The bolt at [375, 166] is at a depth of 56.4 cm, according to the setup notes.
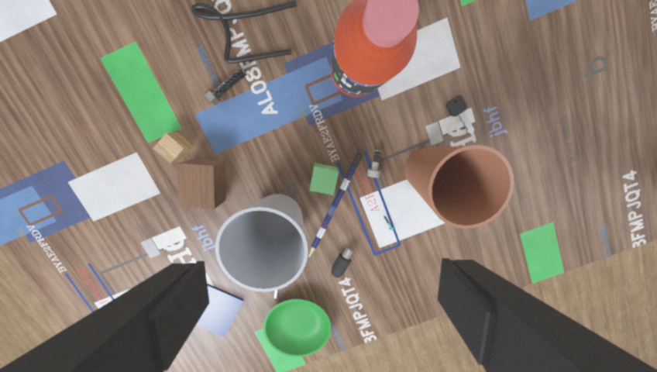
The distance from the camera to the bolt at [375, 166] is 56.4 cm.
